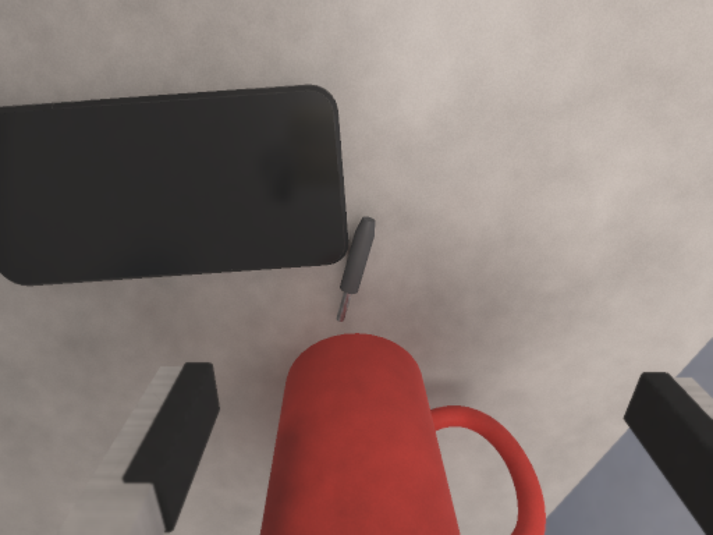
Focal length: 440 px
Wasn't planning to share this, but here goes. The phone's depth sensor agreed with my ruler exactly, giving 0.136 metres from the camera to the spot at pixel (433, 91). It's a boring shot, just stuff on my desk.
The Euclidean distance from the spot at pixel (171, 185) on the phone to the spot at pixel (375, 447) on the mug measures 0.103 metres.
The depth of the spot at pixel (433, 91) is 0.136 metres.
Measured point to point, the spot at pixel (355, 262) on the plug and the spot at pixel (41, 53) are 0.114 metres apart.
